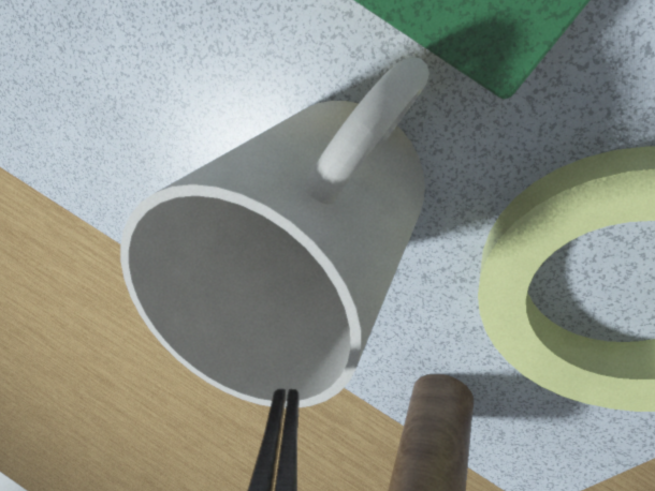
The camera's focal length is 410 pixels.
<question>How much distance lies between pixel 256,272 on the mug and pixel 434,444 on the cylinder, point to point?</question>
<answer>About 125 millimeters, straight-line.</answer>
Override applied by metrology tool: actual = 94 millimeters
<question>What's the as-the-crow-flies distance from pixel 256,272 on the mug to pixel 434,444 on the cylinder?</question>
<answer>From what you told me, 94 millimeters.</answer>
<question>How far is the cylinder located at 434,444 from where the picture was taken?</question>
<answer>The camera is 158 millimeters from the cylinder located at 434,444.</answer>
